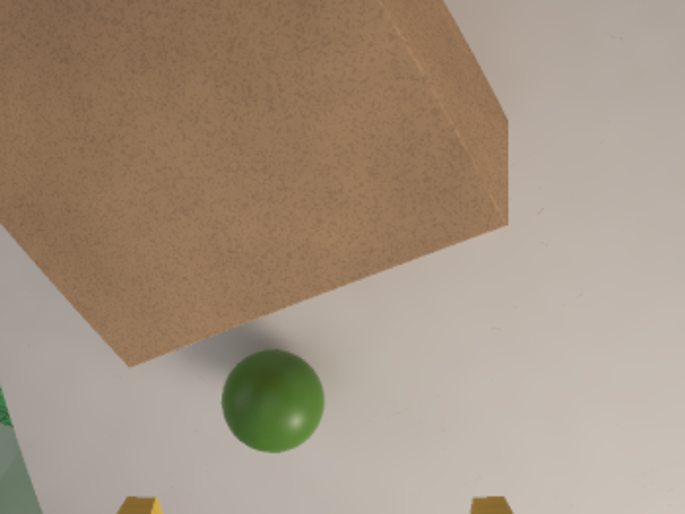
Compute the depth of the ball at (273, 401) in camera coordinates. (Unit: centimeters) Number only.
32.8
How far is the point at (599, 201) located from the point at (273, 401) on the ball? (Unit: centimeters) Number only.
18.4
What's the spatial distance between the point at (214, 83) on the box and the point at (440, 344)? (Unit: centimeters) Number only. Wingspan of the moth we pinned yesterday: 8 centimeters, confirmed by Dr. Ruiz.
20.2
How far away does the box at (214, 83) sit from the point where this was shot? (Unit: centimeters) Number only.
19.2
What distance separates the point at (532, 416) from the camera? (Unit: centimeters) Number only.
36
